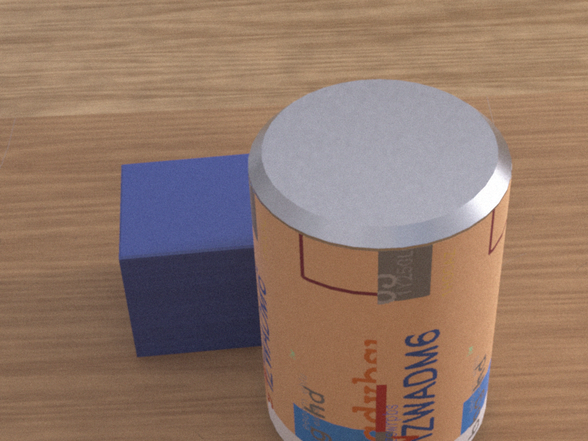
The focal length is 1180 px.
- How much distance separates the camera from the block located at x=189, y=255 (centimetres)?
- Maybe 39.1cm.
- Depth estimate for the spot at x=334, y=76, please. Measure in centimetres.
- I'd estimate 172.6cm.
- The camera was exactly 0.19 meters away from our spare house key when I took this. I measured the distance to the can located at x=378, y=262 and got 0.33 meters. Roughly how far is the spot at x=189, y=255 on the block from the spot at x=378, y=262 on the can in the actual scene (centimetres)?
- Straight line: 10.6cm.
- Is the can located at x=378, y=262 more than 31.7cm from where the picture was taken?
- Yes
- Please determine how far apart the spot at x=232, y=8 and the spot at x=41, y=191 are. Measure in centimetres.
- I get 151.2cm.
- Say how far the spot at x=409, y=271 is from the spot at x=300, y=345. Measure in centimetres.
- 5.1cm
